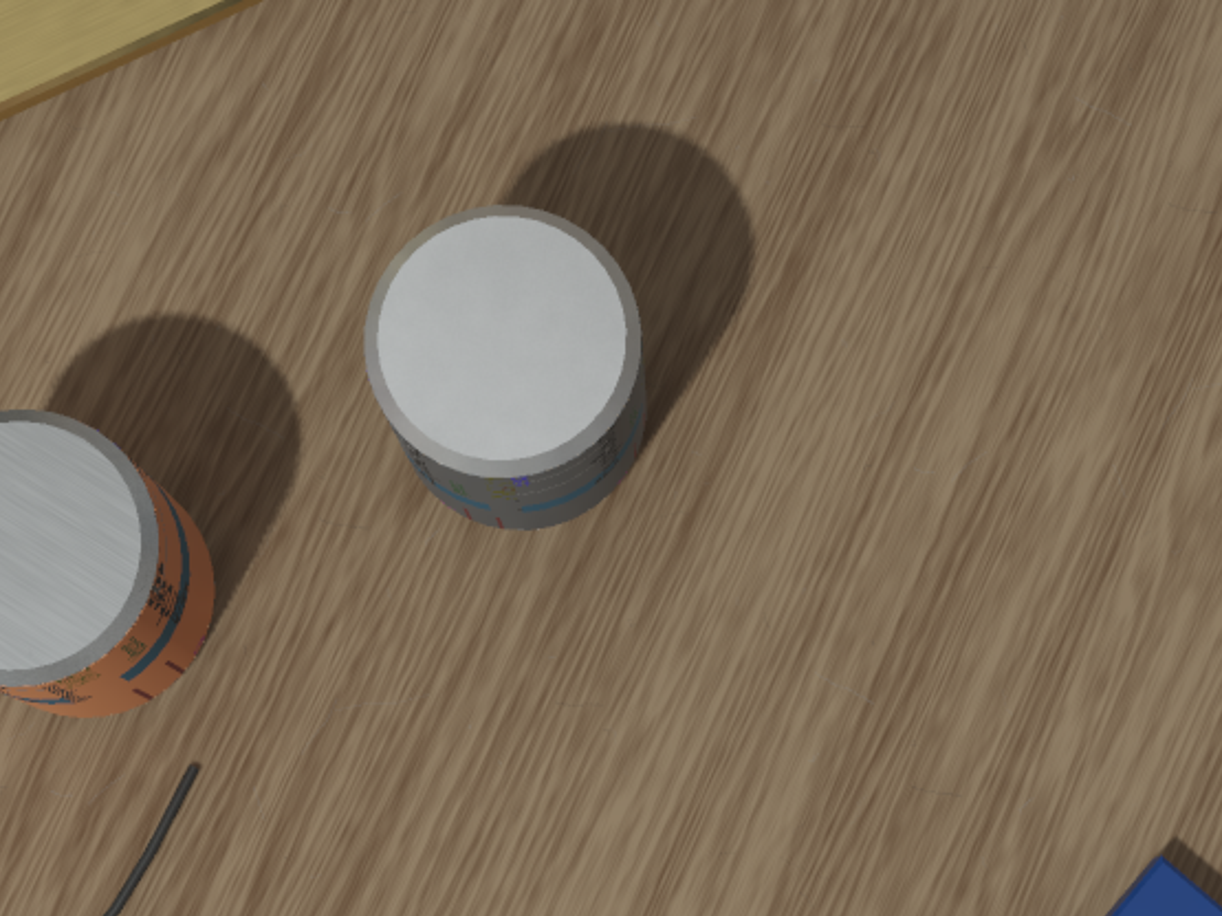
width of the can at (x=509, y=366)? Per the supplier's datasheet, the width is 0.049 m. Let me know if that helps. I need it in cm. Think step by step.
Actual span: about 4.9 cm (your figure)
Answer: 4.9 cm
